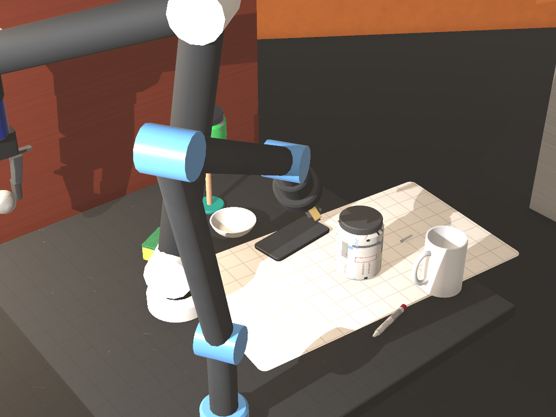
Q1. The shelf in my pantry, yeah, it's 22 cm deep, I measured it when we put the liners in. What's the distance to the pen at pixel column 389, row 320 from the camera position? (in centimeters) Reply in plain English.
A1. Roughly 154 cm.

